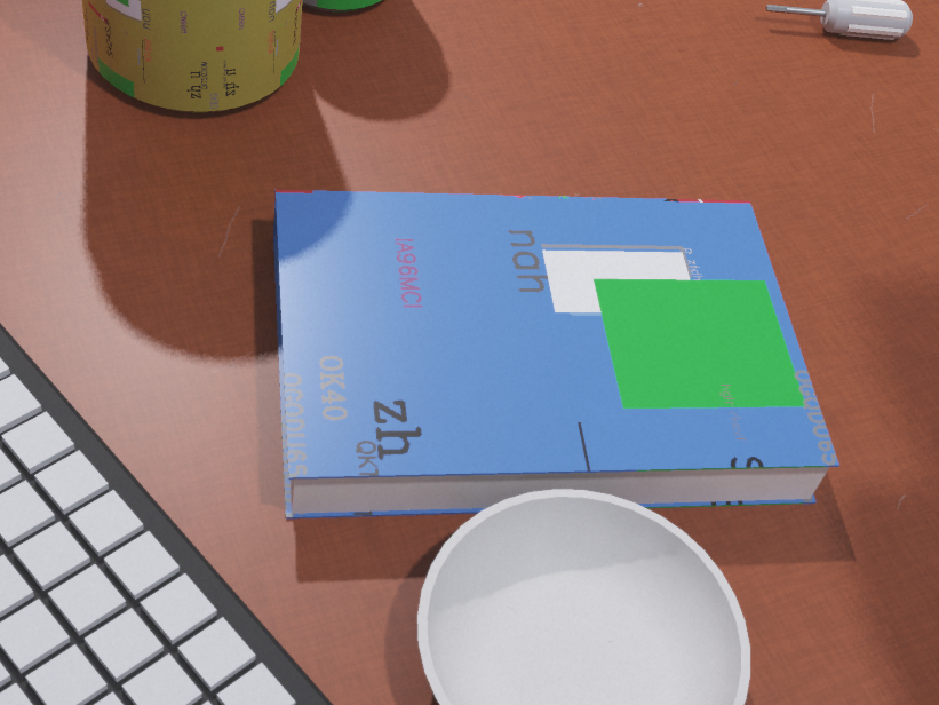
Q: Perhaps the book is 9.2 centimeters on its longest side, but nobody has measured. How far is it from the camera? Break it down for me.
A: Actual size ≈ 19.1 cm
Edges: (279, 354), (797, 339)
Size in pixels = √((797 − 279)² + (354 − 339)²) = 518 px
Focal length ≈ 1360 px
Depth = focal length × actual size ÷ size in pixels = 1360 × 19.1 ÷ 518 = 50.1 cm
